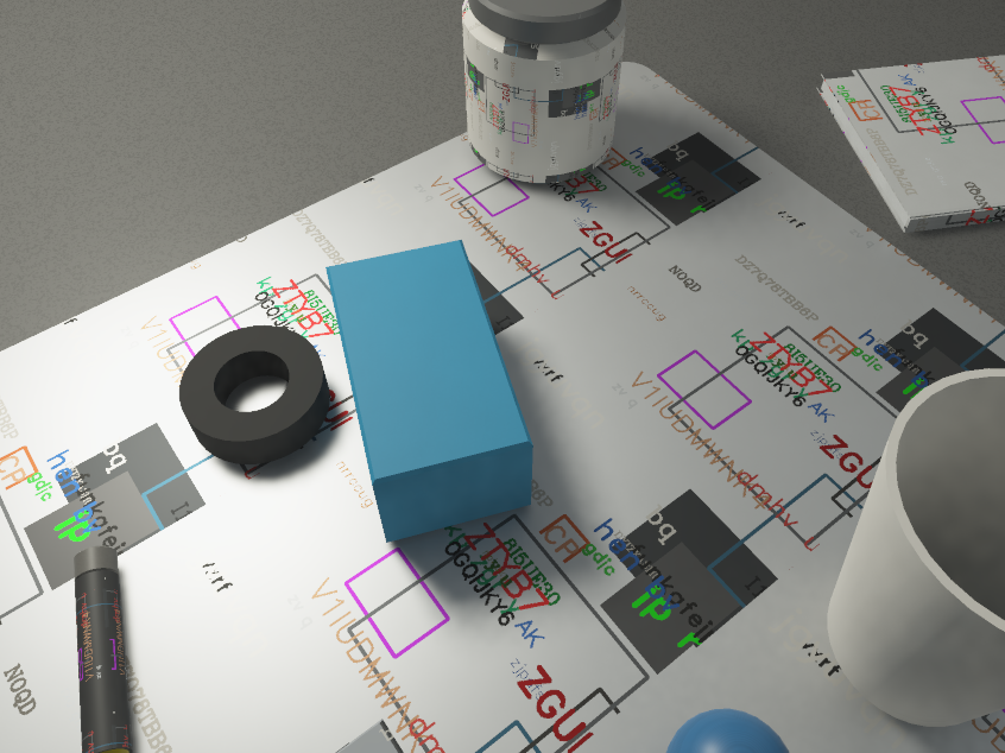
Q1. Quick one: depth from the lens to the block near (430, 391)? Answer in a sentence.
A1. Its depth is about 35 centimeters.

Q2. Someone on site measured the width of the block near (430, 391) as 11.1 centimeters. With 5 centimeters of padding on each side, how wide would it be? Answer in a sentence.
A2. That would be 21.1 centimeters.

